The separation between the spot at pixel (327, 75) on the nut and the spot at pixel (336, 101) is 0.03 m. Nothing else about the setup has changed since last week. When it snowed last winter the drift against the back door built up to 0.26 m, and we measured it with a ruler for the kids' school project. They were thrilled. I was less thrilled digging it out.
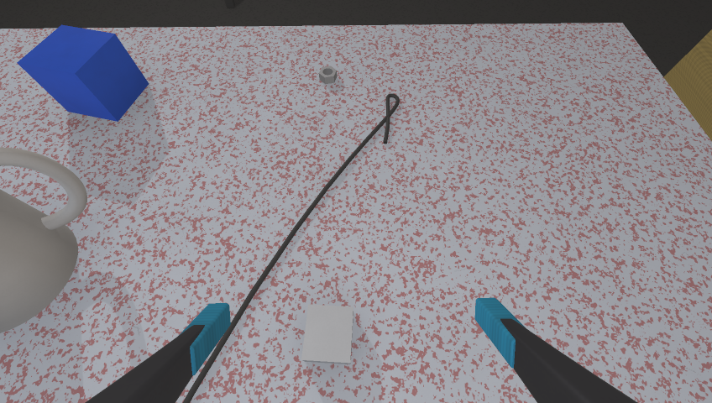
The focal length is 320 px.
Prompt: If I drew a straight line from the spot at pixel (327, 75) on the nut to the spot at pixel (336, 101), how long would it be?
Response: 0.03 m

